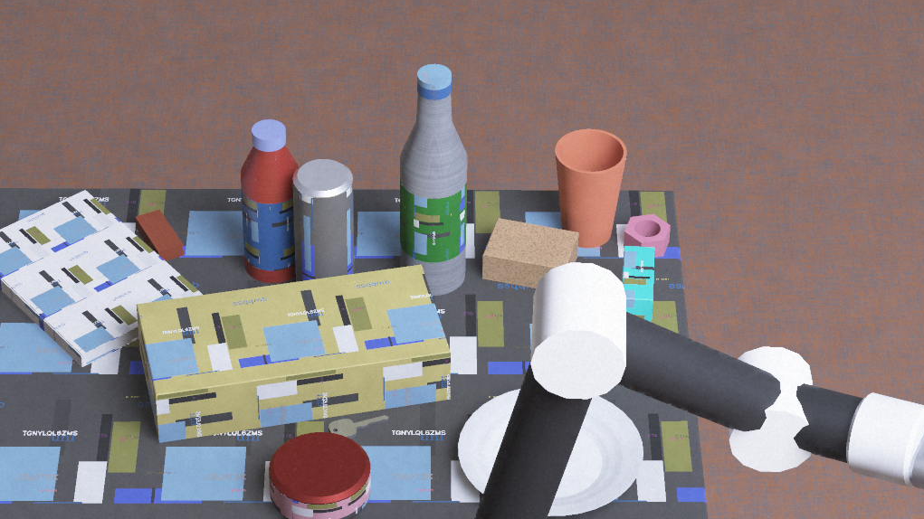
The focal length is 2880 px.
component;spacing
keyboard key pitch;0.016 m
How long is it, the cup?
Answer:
Approx. 0.11 m
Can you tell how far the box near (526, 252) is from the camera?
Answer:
Approx. 2.64 m
